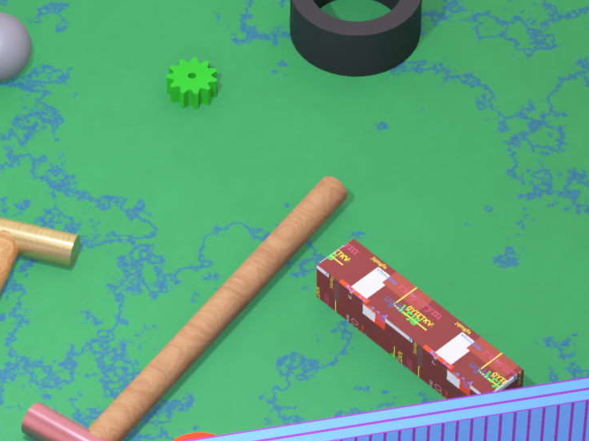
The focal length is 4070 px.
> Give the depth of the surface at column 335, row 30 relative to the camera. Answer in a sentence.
In camera coordinates, the surface at column 335, row 30 has a depth of 3.31 m.
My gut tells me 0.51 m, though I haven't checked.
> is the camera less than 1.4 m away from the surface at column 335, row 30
Nope
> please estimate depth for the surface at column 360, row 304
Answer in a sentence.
The range from the camera to the surface at column 360, row 304 is 3.13 m.
